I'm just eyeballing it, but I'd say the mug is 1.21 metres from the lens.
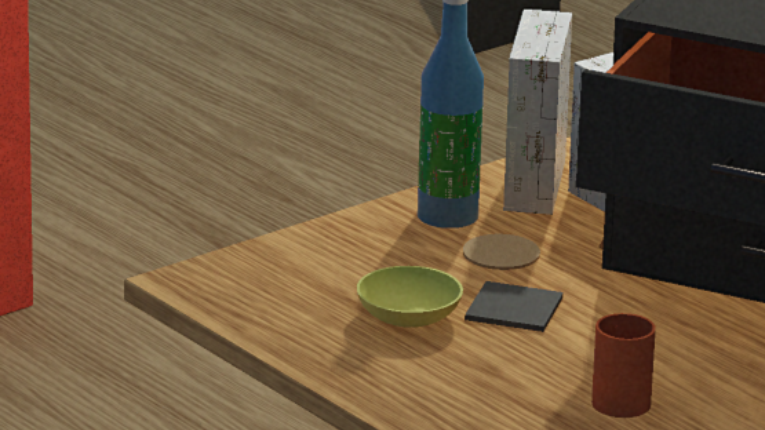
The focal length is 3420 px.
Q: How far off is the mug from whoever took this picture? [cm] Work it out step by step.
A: True size ≈ 11.5 cm
Edges: (620, 417), (626, 314)
Size in the image = sqrt((626 - 620)^2 + (417 - 314)^2) = 103 px
Depth = focal length * true size / size in the image = 3420 * 11.5 / 103 = 381.8 cm
